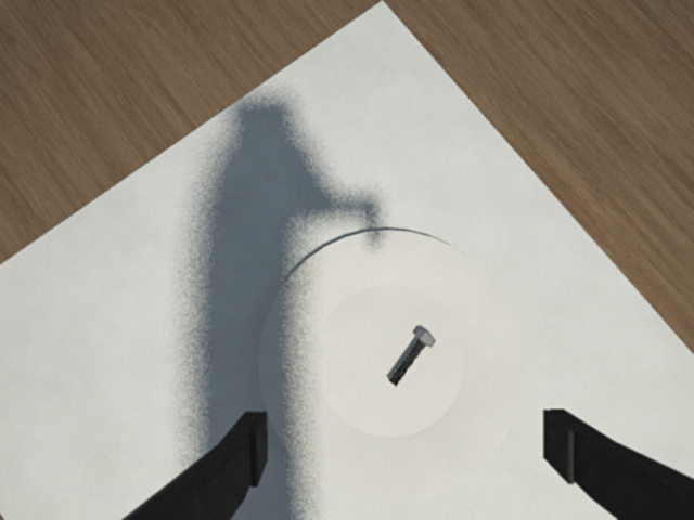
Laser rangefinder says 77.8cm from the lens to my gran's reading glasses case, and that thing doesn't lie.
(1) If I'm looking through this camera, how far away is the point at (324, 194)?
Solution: Somewhere near 45.3cm.
